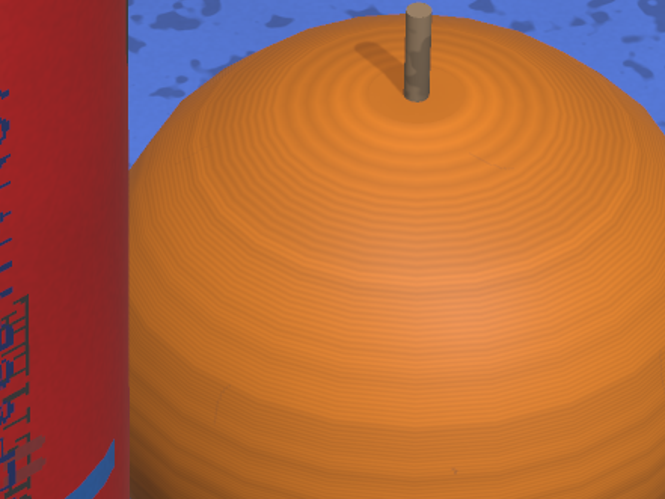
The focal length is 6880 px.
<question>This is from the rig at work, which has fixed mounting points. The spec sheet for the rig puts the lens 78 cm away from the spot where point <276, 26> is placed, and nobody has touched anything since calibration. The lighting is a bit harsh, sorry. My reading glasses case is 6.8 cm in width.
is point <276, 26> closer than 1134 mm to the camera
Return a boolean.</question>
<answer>True</answer>
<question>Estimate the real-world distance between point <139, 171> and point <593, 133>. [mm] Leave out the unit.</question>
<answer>46</answer>
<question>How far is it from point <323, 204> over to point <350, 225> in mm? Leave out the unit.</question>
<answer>4</answer>
